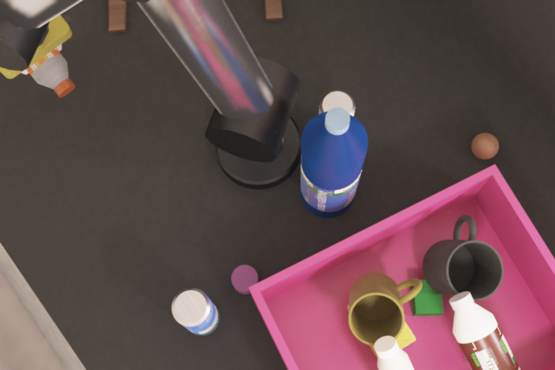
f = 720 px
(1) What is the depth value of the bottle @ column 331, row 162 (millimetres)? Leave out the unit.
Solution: 922
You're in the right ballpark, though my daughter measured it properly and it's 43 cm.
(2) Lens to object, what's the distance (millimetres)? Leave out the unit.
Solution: 430
